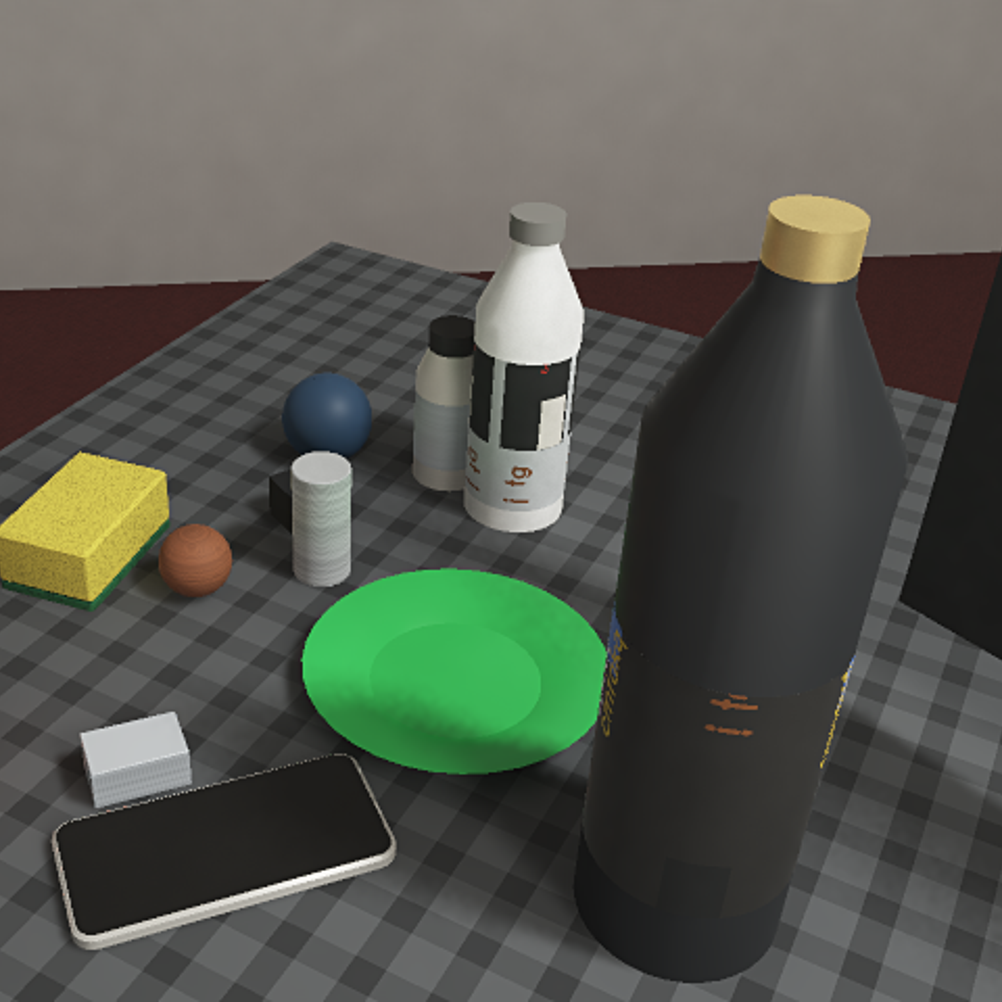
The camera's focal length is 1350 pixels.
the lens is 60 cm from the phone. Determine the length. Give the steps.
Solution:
Depth = 60.0 cm (given)
Edge pixels: (64, 890), (375, 802)
Span in the image = √((375 - 64)² + (890 - 802)²) = 323 px
Physical span = depth × span in the image / focal length = 60.0 × 323 / 1350 = 14.4 cm
